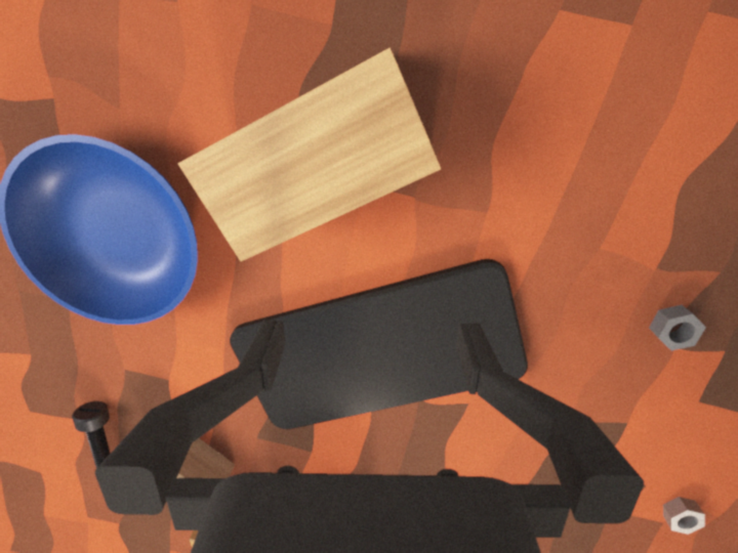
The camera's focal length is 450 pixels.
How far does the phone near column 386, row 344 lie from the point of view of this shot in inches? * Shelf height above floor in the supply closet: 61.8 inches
9.6 inches
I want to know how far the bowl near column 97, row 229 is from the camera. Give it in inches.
9.1 inches
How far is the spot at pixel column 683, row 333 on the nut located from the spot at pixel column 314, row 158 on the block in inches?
8.3 inches
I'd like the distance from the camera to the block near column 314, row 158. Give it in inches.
6.2 inches
